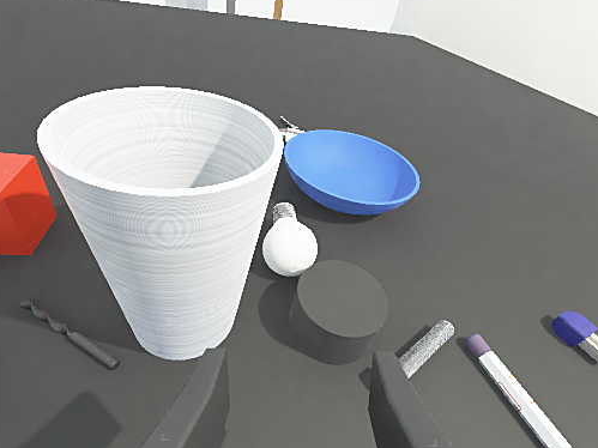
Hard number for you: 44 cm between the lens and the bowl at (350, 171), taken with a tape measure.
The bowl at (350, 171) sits 44 cm from the camera.
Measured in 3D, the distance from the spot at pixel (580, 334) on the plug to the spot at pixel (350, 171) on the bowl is 28.5 cm.
